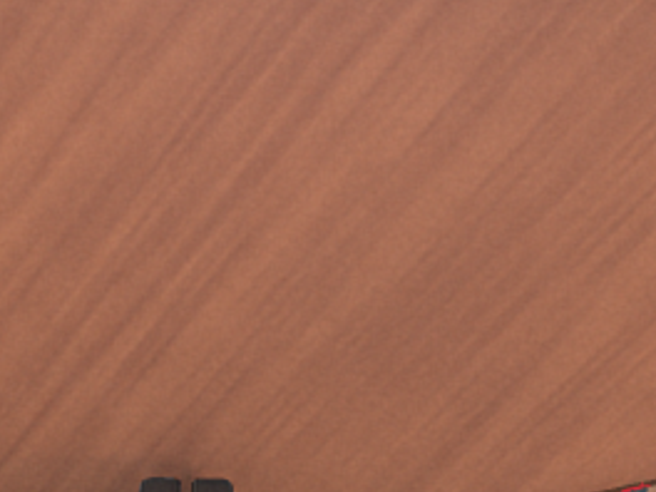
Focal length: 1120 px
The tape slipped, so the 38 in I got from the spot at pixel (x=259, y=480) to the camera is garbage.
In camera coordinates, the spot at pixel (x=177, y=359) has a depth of 4 in.
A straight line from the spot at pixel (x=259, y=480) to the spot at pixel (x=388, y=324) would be 1 in long.
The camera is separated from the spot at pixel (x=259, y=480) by 4 in.
